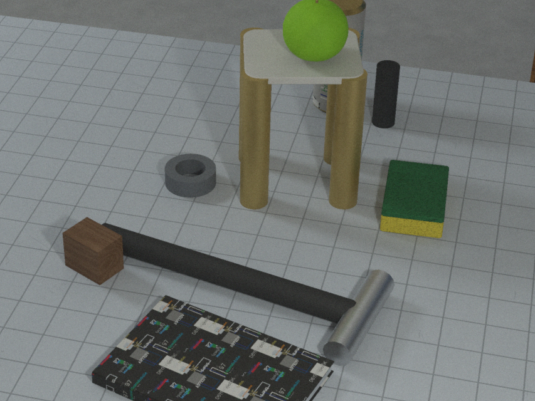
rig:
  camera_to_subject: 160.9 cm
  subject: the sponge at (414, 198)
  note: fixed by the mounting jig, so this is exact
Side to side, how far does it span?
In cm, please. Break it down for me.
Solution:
Depth = 160.9 cm (your figure)
Edges: (384, 195), (445, 202)
Size in pixels = sqrt((445 - 384)^2 + (202 - 195)^2) = 61 px
Focal length: about 1260 px
Actual size = depth * size in pixels / focal length = 160.9 * 61 / 1260 = 7.8 cm
